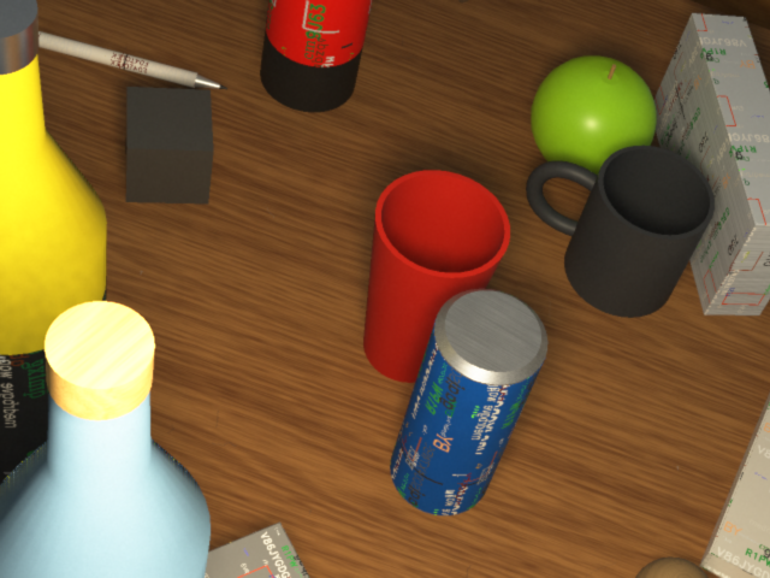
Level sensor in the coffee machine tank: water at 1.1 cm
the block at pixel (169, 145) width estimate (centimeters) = 4.6
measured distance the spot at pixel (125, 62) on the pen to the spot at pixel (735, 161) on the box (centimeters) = 37
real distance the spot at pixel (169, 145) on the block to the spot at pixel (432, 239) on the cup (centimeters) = 15.6
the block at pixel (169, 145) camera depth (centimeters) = 78.8
